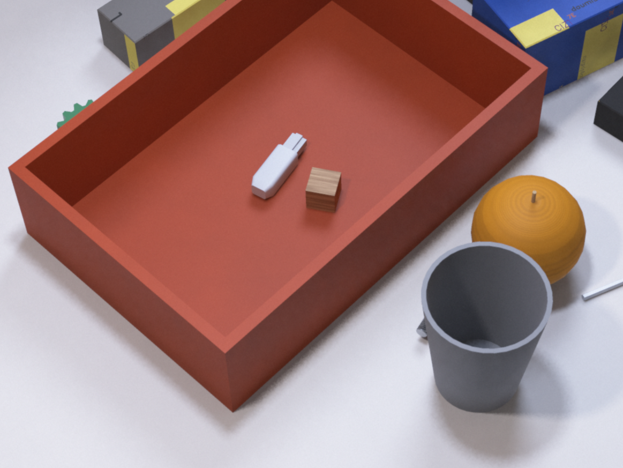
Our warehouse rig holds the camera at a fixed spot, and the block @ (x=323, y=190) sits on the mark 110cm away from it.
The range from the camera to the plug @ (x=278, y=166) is 111.9cm.
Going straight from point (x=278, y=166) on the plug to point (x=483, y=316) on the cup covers 18.5cm.
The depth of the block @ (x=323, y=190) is 110cm.
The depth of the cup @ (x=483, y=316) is 103.6cm.
